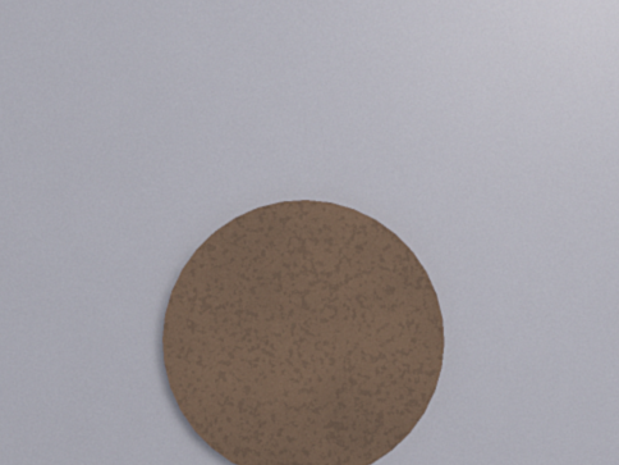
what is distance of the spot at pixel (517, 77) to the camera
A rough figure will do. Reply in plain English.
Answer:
Roughly 12 in from the viewpoint.
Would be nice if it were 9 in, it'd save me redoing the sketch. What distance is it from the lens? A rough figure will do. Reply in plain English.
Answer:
Depth: 12 in.
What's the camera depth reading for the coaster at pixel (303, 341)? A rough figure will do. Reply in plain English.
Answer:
Looks like 11 in.
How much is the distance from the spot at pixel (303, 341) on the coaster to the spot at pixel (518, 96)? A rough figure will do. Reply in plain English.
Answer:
Around 5 in.
